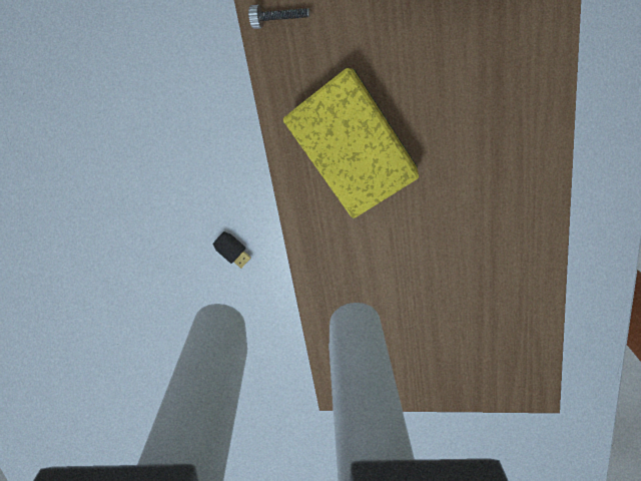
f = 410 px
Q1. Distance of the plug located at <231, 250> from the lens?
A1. 35.1 centimetres

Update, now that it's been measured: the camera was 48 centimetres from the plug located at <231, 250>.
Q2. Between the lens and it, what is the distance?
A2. 48 centimetres

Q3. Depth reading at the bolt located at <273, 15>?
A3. 37.8 centimetres

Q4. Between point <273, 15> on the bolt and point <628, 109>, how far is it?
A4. 33.2 centimetres

